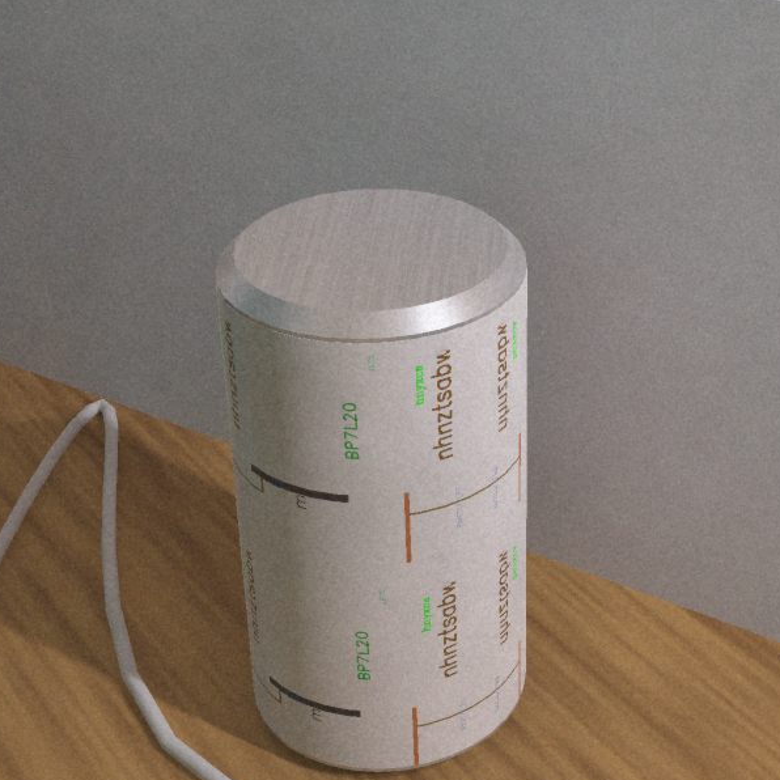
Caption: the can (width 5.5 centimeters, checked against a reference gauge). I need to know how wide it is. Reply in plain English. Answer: Based on your figure, 5.5 centimeters.
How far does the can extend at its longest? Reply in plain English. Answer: It's 11.5 centimeters long.
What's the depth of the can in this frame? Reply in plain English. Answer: Depth: 30 centimeters.
